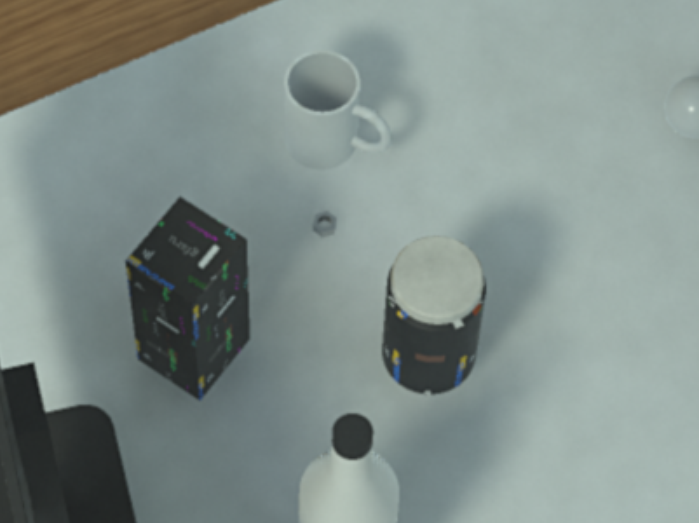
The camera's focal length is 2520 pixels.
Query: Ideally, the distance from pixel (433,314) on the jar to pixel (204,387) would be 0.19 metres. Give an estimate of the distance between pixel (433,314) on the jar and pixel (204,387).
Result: Roughly 0.23 metres.
